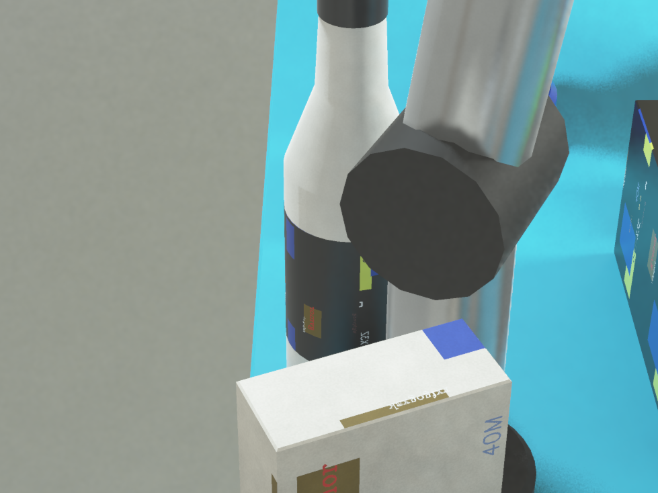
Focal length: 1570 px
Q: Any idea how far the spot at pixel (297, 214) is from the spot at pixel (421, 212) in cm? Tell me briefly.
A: Straight line: 13.1 cm.
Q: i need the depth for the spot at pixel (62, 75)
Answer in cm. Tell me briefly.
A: I'd estimate 280.4 cm.
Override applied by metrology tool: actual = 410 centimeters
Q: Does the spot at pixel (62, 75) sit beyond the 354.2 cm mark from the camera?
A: yep
